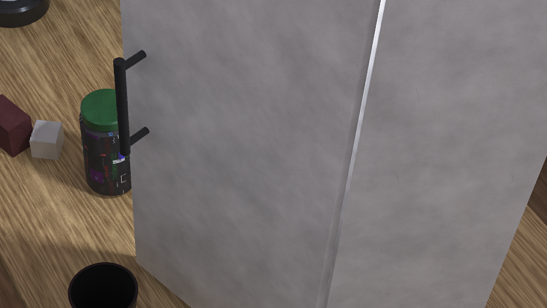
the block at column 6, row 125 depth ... 1.339 metres
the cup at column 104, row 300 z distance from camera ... 1.196 metres
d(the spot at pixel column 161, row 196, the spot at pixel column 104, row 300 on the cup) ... 0.161 metres
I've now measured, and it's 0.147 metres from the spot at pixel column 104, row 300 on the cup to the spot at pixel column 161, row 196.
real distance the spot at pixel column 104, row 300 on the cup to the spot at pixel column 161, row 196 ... 0.147 metres
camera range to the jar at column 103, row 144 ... 1.146 metres
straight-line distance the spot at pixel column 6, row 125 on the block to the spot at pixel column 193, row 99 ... 0.422 metres
